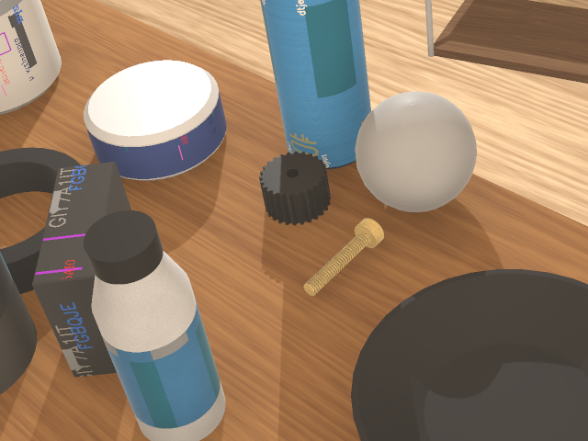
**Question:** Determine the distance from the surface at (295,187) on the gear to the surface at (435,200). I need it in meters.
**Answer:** About 0.079 meters

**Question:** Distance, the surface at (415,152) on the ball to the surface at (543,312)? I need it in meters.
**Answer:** About 0.104 meters

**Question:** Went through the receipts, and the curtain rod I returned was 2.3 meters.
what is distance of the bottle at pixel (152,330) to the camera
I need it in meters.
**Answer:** About 0.421 meters

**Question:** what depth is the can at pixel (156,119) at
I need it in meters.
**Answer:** About 0.607 meters

